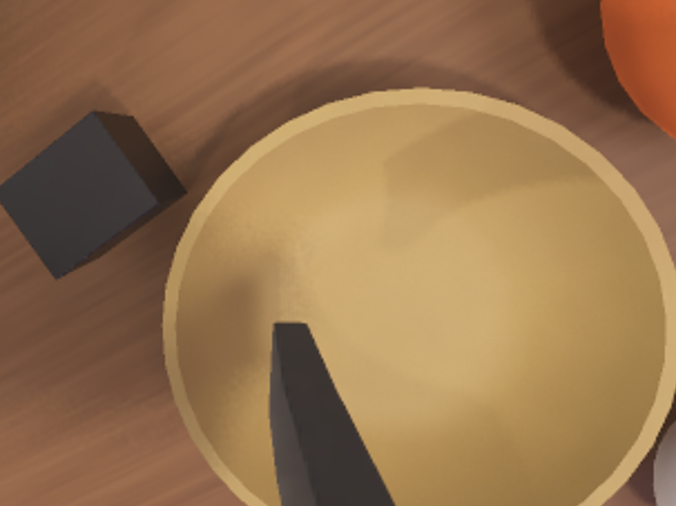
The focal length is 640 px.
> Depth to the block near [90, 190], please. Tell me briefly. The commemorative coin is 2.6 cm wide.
Its depth is about 12.7 cm.
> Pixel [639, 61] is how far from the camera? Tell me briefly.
Somewhere near 12.1 cm.
